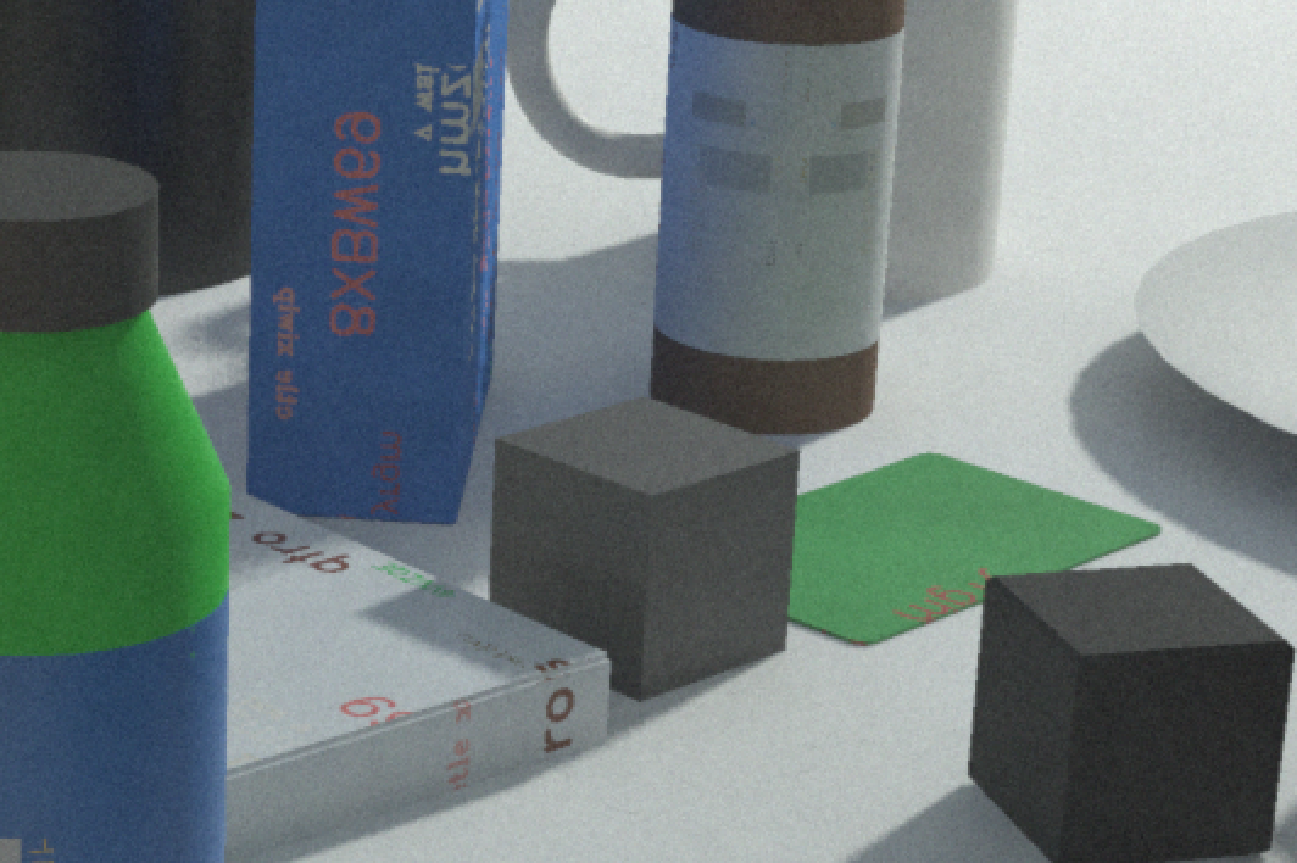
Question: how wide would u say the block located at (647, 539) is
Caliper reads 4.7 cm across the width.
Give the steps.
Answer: True span = 4.7 cm (given)
No estimate is needed, so the answer is 4.7 cm.
